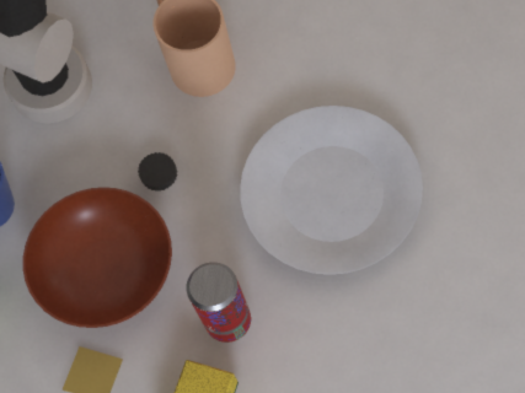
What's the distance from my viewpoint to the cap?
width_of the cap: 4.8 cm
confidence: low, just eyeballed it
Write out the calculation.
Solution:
Actual size ≈ 4.7 cm
Edges: (144, 158), (171, 185)
Apparent size = √((171 - 144)² + (185 - 158)²) = 38 px
Focal length ≈ 1160 px
Distance from the camera = focal length × actual size / apparent size = 1160 × 4.7 / 38 = 143.5 cm
